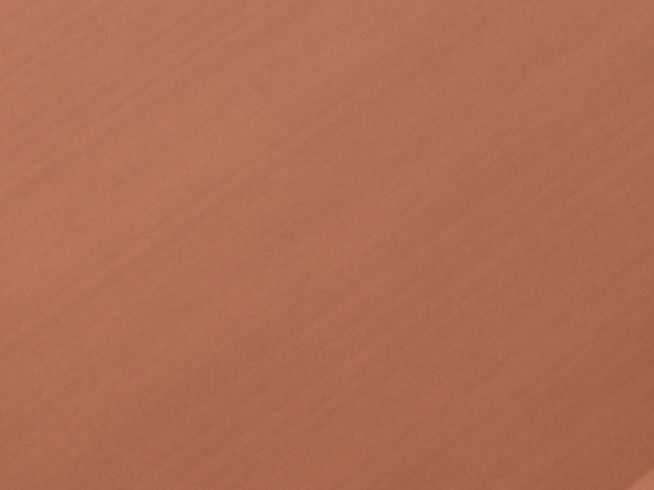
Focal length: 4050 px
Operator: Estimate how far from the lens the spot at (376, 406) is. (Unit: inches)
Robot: Around 25.6 in
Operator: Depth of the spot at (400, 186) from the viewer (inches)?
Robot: Around 24.3 in
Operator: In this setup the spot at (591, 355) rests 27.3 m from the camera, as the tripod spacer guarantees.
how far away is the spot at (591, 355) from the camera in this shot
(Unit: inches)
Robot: Roughly 27.3 in. The 27.3 m figure must have the wrong number or unit.
